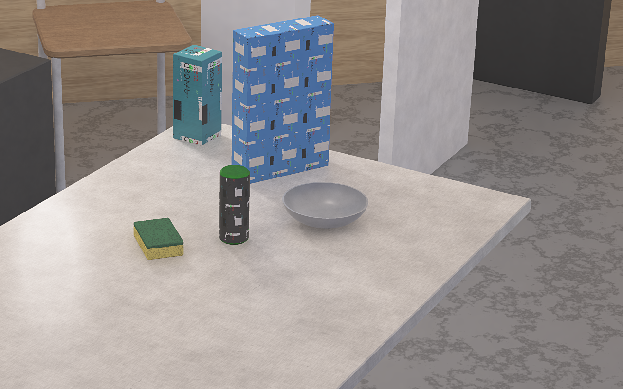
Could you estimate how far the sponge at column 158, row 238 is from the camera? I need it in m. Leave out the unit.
2.65

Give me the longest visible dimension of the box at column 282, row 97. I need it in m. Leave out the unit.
0.3

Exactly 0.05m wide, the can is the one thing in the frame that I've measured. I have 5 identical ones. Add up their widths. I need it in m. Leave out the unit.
0.25

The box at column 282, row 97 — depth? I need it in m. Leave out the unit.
2.81

